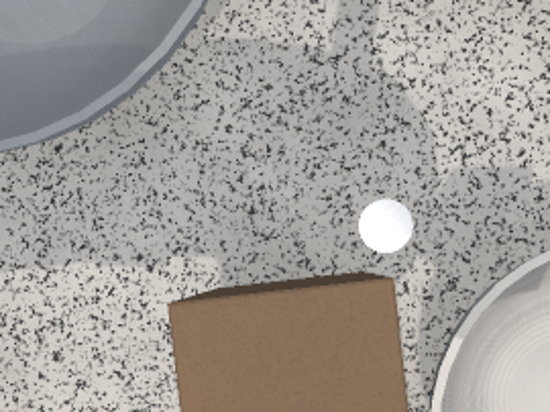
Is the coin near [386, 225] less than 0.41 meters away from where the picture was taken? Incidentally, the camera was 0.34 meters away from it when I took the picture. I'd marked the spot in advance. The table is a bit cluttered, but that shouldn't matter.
yes
